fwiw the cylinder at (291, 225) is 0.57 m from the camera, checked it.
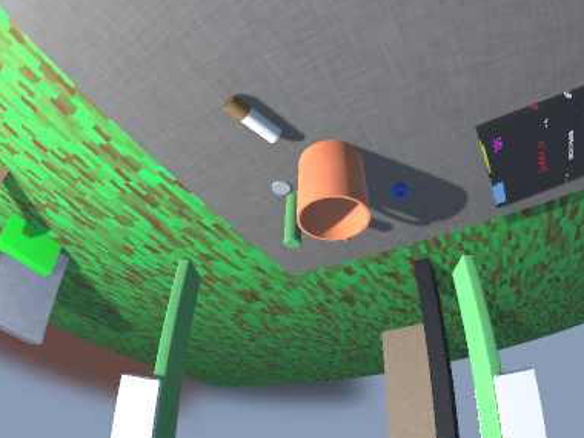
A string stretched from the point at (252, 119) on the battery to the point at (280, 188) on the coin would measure 0.17 m.
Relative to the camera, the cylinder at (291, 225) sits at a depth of 0.57 m.
